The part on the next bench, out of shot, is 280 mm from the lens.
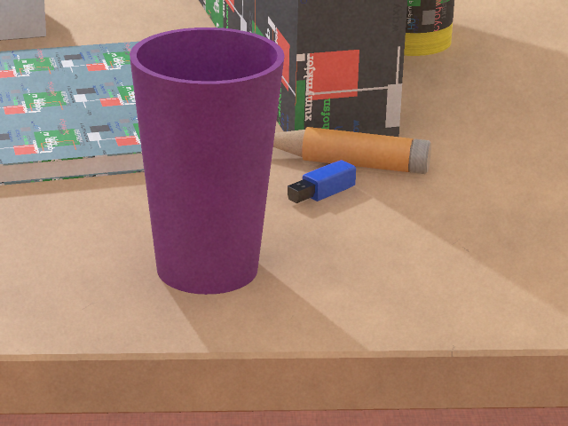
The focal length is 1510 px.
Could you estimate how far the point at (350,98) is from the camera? 808 mm
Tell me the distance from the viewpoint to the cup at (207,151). 634 mm
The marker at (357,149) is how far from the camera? 784 mm
